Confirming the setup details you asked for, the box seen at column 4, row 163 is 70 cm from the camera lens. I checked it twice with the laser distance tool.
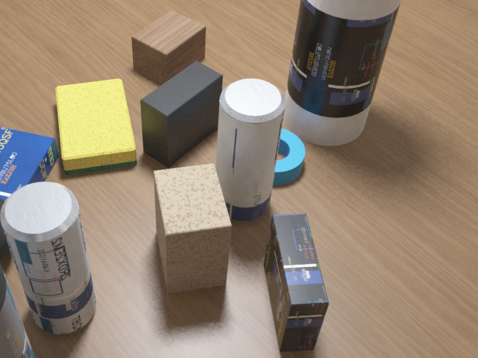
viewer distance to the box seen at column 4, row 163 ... 70 cm
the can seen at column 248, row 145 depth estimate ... 59.6 cm
